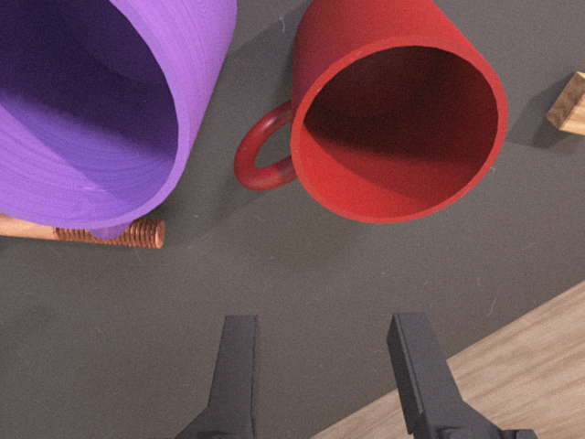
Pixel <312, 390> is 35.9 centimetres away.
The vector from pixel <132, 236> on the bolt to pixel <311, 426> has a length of 29.3 centimetres.
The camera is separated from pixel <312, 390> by 35.9 centimetres.
